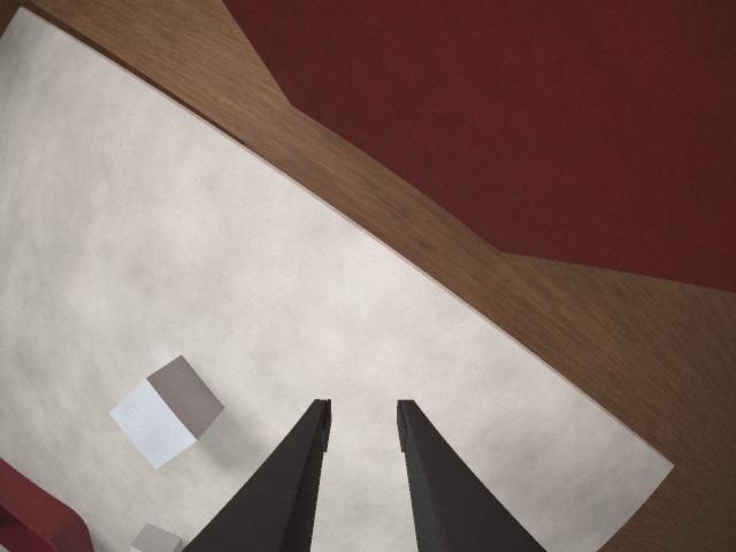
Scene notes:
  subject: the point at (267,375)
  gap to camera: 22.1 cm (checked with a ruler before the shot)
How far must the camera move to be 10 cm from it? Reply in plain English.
That would be 12.1 cm.

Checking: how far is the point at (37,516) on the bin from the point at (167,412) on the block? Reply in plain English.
A straight line from the point at (37,516) on the bin to the point at (167,412) on the block would be 26.7 cm long.

